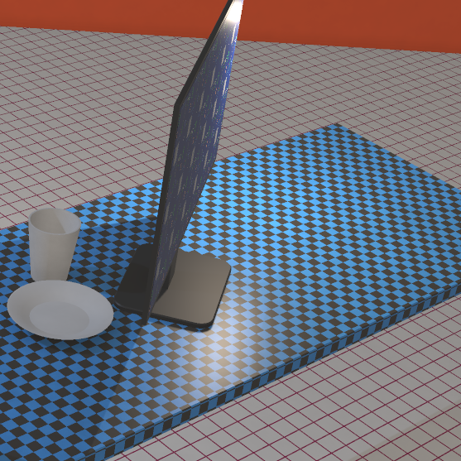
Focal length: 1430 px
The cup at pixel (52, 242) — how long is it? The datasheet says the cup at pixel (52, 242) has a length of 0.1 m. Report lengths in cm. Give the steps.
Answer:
True size: about 10.0 cm (from the question)
There's nothing to calculate: the length is 10.0 cm.
